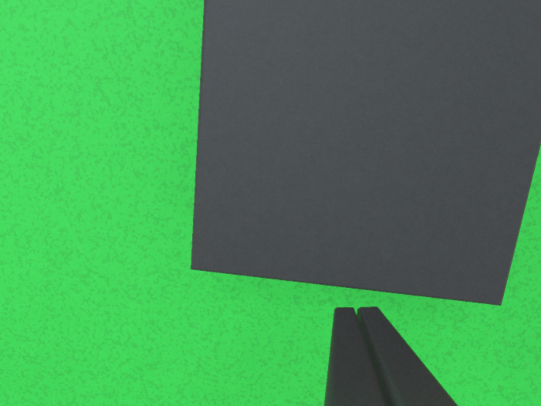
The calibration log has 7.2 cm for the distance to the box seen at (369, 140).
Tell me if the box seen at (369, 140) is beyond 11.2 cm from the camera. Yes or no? No.
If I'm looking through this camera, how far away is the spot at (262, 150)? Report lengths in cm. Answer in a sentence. Relative to the camera, the spot at (262, 150) sits at a depth of 7.4 cm.
